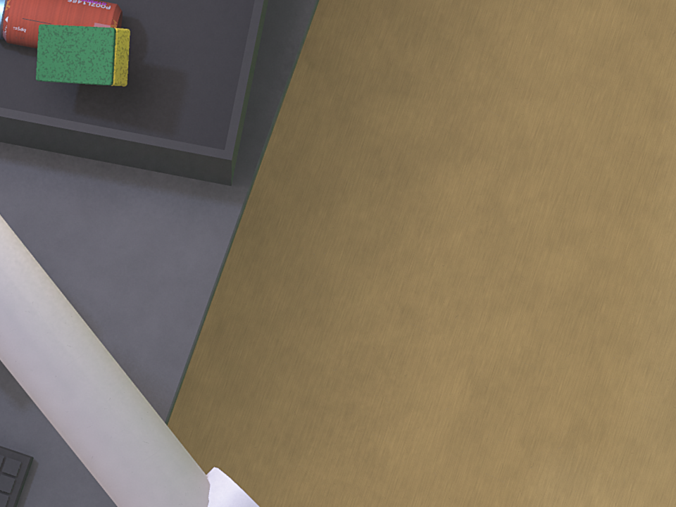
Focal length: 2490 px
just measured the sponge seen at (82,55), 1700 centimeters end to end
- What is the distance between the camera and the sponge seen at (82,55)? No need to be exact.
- 262 centimeters
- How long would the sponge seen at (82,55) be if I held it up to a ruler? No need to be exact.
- 1700 centimeters can't be right. It looks like about 10 centimeters.
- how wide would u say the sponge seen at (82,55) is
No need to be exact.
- 6 centimeters
